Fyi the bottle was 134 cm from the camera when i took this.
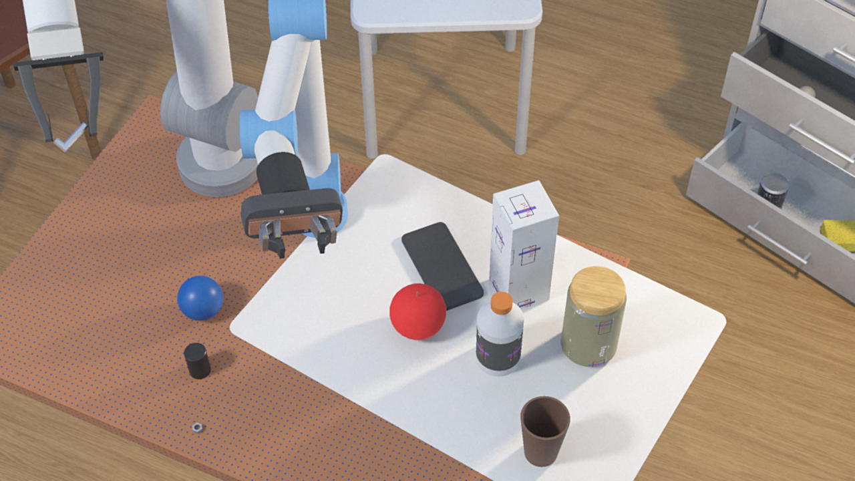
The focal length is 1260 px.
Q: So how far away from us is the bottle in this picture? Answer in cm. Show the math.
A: Depth ≈ 134.0 cm (as stated)
So the depth is 134.0 cm.
